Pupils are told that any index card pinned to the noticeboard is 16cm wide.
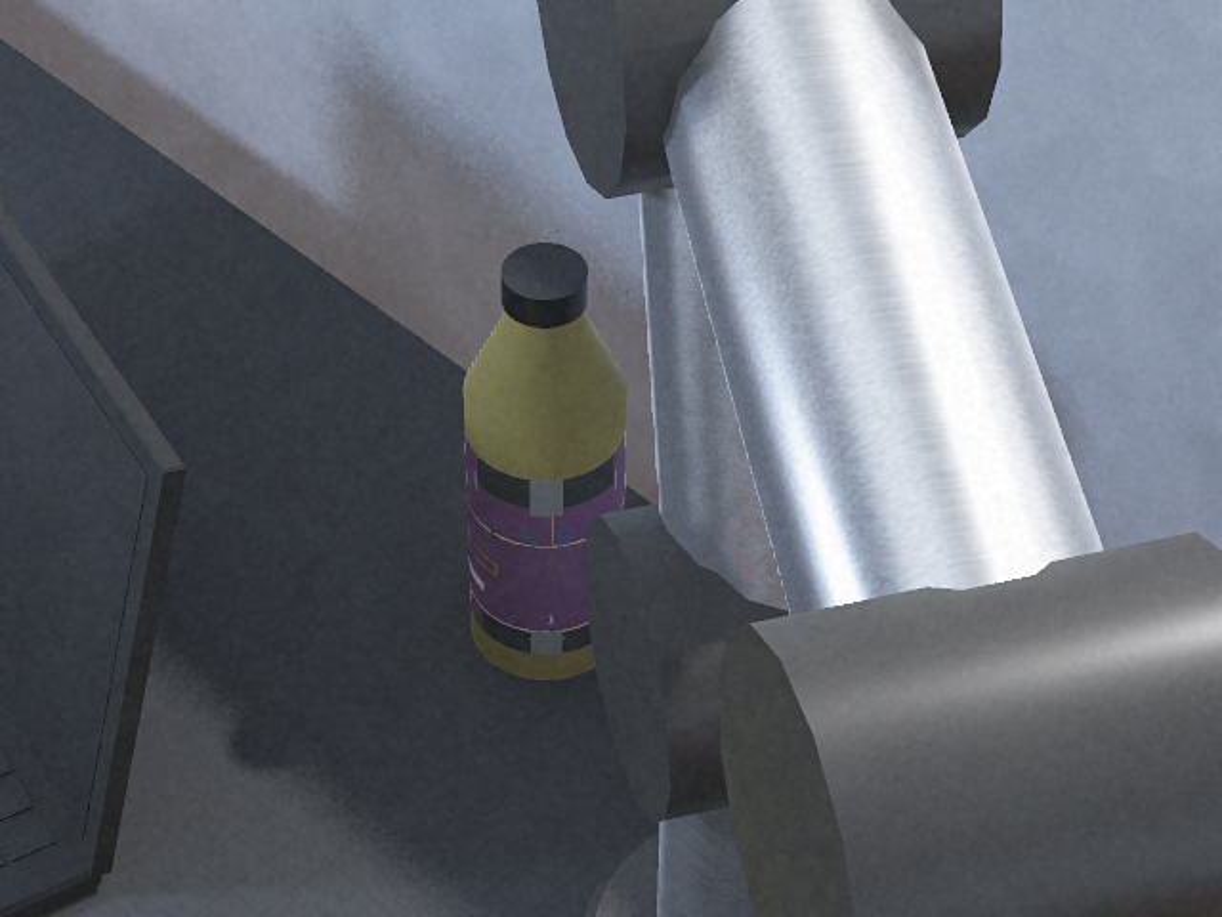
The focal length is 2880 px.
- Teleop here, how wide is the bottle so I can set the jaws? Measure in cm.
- Somewhere near 5.7cm.
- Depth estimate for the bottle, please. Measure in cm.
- 101.3cm.
